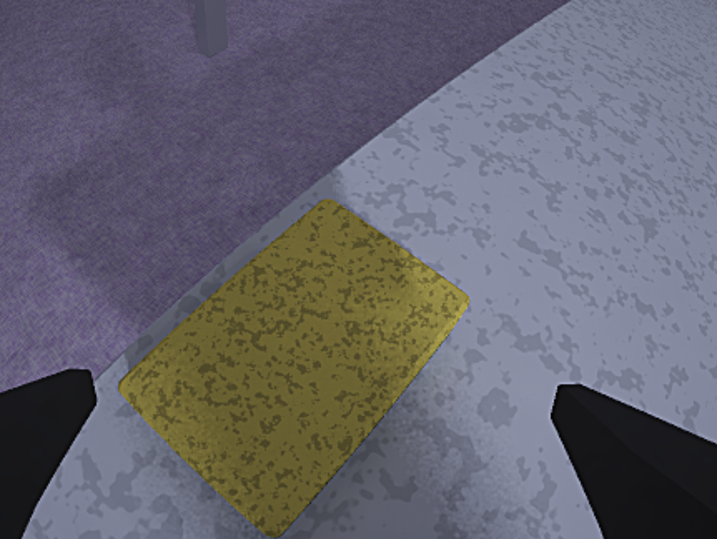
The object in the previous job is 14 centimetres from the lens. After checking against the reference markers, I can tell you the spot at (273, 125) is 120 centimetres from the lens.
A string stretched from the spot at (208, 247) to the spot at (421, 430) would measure 90 centimetres.
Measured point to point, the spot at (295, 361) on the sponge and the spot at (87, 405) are 5.6 centimetres apart.
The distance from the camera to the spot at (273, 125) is 120 centimetres.
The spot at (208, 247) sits 96.8 centimetres from the camera.
